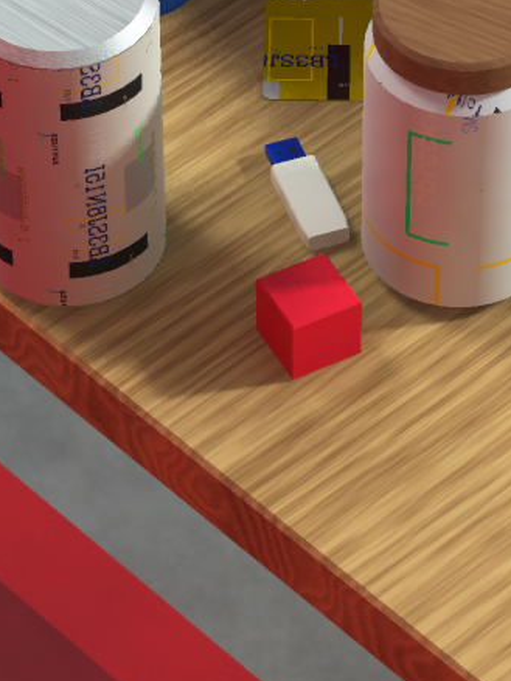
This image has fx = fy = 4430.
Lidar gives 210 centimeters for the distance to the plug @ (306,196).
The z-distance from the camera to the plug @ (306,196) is 210 centimeters.
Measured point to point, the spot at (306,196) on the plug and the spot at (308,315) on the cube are 10.3 centimeters apart.
